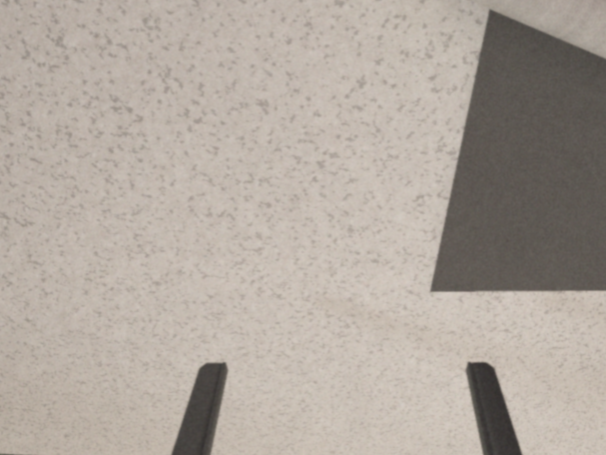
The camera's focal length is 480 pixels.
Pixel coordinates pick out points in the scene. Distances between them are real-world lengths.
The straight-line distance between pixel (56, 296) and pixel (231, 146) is 88 millimetres.
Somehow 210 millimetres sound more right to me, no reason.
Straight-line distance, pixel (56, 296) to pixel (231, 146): 88 millimetres.
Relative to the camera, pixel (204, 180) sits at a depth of 130 millimetres.
